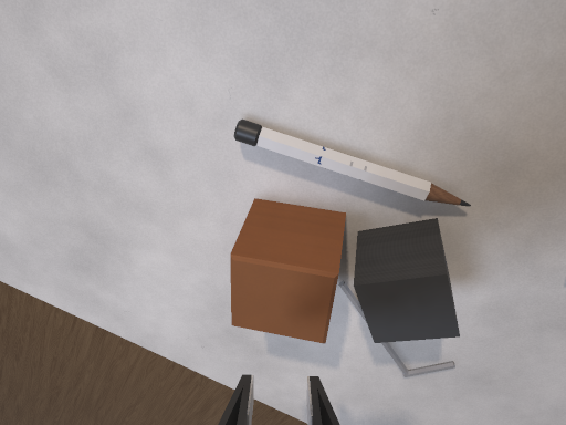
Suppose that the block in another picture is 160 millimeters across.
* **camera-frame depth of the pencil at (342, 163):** 160 millimeters
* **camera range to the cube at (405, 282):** 155 millimeters
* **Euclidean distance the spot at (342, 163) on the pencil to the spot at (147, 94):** 80 millimeters
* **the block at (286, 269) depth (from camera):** 153 millimeters
